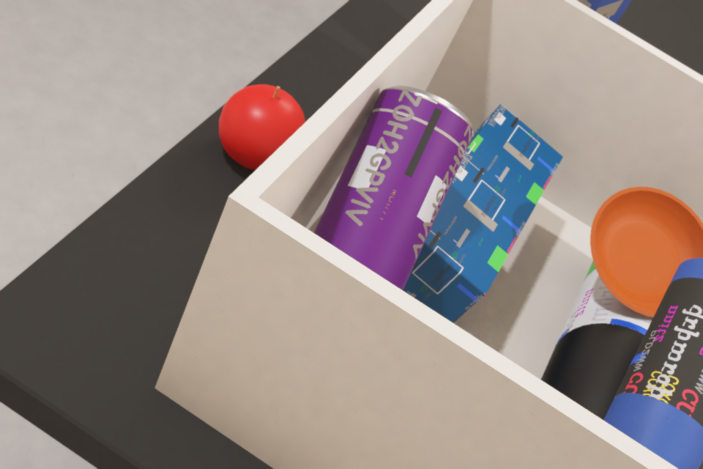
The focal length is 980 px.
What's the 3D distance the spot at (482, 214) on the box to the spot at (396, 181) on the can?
0.124 m
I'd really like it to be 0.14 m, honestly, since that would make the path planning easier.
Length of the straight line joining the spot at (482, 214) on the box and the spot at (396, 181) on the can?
0.124 m
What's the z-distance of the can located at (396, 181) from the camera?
0.593 m
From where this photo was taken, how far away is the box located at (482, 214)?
0.696 m
